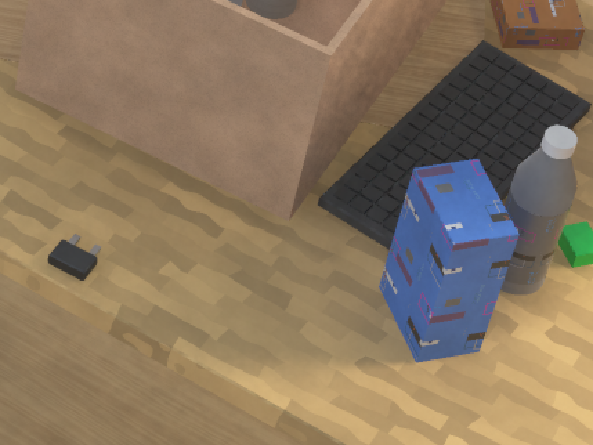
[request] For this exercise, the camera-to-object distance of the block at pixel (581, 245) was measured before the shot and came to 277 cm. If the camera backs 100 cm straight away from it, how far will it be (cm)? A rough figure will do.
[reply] Going by the figure you gave, it's 377 cm.
